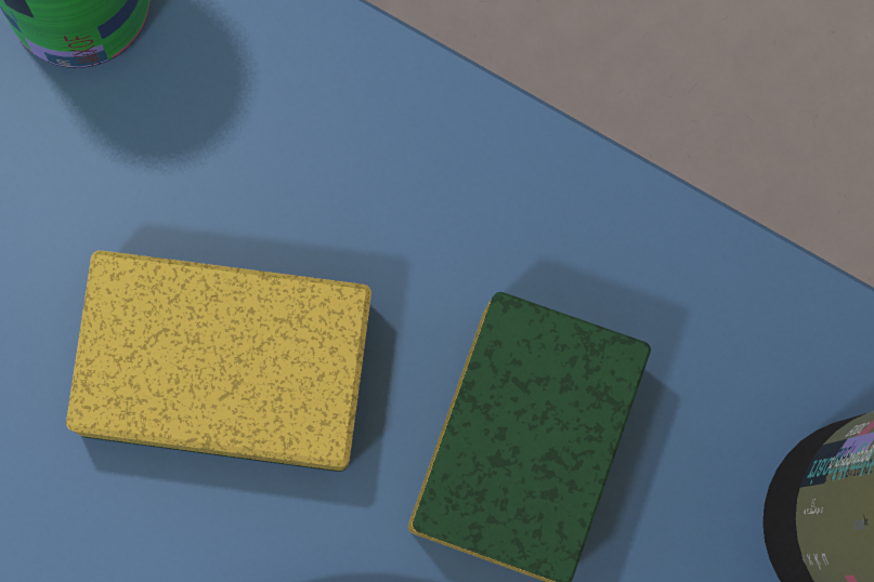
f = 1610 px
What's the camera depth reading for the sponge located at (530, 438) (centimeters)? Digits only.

54

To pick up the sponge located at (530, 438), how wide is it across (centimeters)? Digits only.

6

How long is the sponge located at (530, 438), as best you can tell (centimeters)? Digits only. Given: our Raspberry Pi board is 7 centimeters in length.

9

